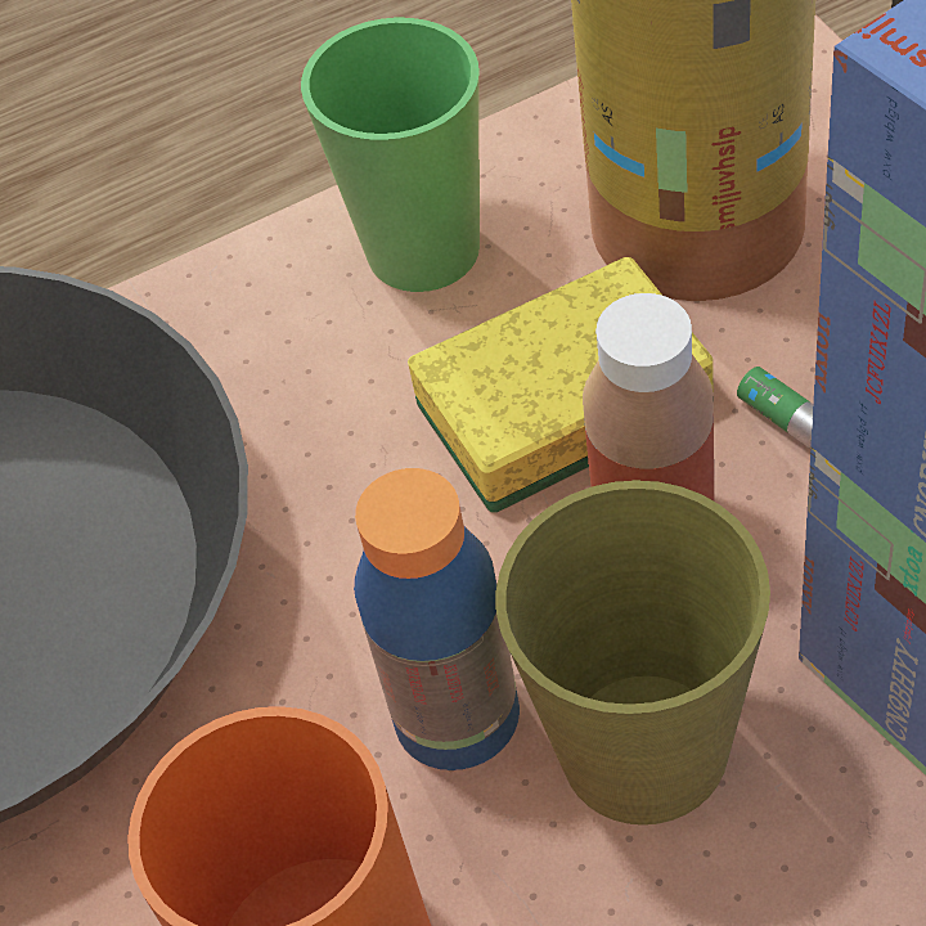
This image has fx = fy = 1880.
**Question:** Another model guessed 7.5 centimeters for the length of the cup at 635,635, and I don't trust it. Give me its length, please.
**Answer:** approximately 10.6 centimeters

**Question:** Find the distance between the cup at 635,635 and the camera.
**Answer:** approximately 62.5 centimeters

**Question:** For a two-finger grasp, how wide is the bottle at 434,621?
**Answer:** approximately 3.9 centimeters

